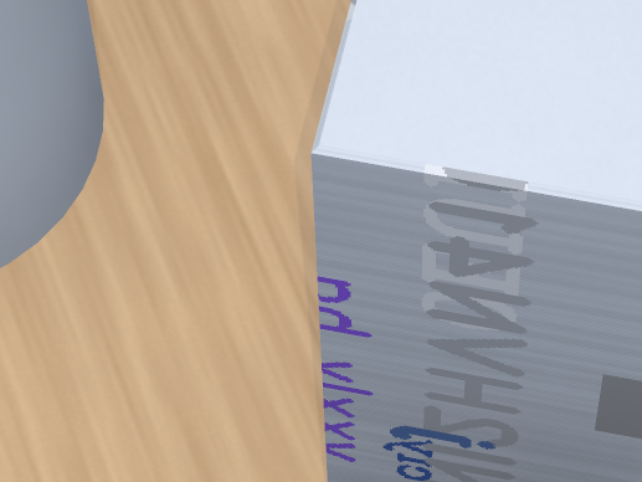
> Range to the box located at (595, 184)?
304 mm
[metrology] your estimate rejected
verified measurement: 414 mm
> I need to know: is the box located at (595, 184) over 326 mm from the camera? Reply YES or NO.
YES
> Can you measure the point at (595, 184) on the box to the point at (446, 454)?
104 mm
